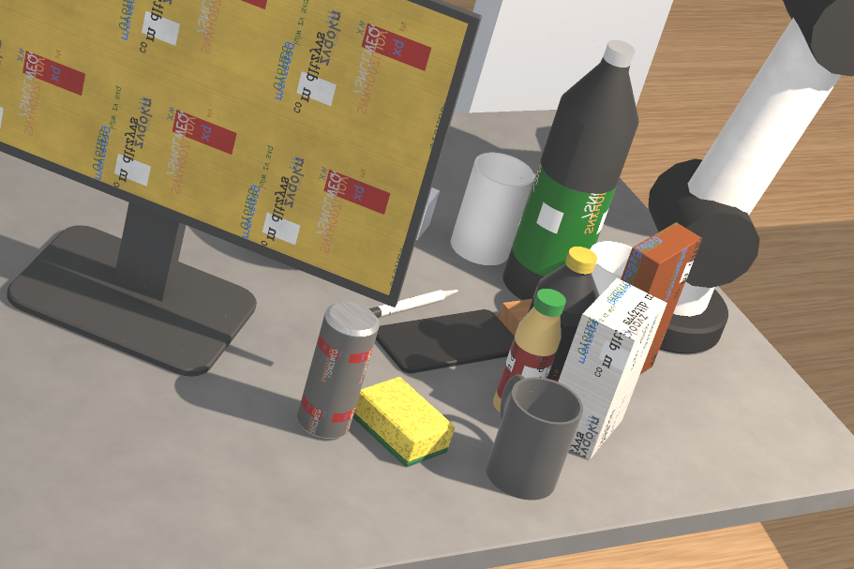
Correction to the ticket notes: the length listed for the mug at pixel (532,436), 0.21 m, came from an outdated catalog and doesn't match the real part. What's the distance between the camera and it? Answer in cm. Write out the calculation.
True size ≈ 12.0 cm
Opposite edges: (511, 495), (550, 380)
Apparent size = √((550 - 511)² + (495 - 380)²) = 121 px
Focal length ≈ 2090 px
Distance from the camera = focal length × true size / apparent size = 2090 × 12.0 / 121 = 207.3 cm
